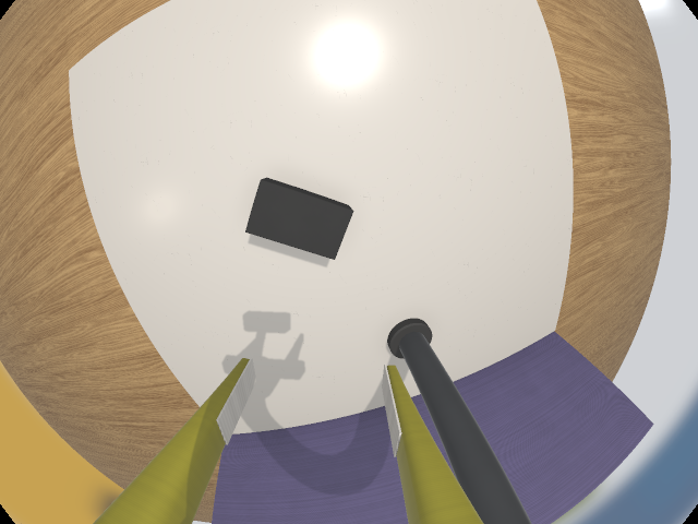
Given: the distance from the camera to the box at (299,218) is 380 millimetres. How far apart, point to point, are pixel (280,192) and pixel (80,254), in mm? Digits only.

1677

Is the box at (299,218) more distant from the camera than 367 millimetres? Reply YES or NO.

YES

